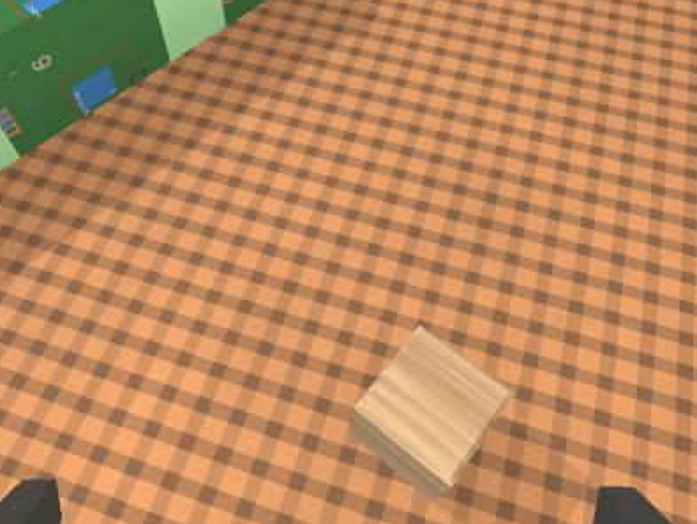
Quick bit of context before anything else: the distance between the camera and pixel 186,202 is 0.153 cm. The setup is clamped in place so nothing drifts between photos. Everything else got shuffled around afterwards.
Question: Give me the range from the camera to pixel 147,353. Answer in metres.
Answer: Approximately 0.134 m.

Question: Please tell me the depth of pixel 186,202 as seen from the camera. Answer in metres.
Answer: 0.153 cm can't be right. It looks like about 0.153 m.

